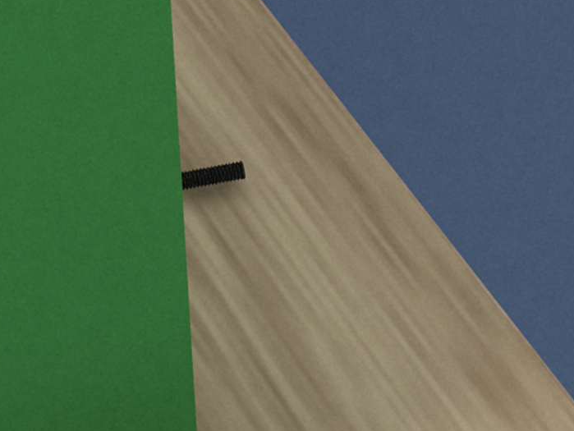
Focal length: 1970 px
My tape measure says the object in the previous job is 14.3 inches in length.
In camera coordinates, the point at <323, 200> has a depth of 19.5 inches.
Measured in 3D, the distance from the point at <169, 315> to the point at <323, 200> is 7.9 inches.
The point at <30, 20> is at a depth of 9.5 inches.
